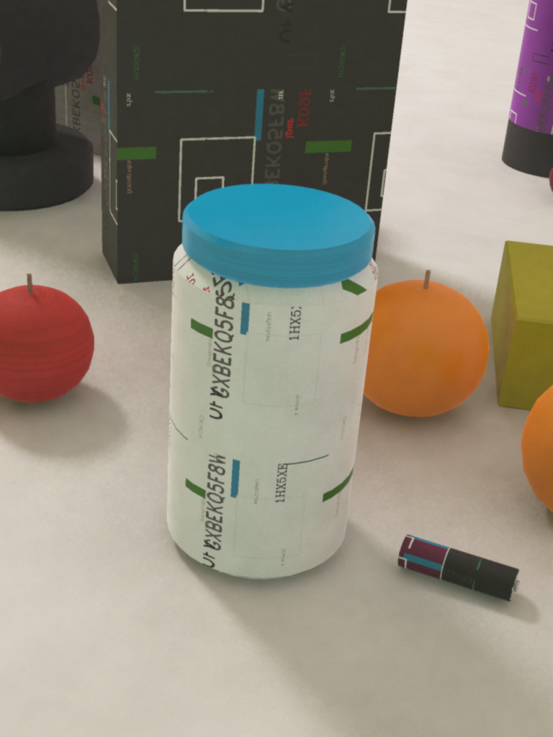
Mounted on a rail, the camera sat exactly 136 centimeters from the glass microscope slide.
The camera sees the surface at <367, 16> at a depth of 66.6 centimeters.
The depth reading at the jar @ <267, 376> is 39.6 centimeters.
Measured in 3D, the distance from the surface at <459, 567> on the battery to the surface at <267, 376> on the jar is 12.6 centimeters.
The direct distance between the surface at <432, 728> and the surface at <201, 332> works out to 16.8 centimeters.
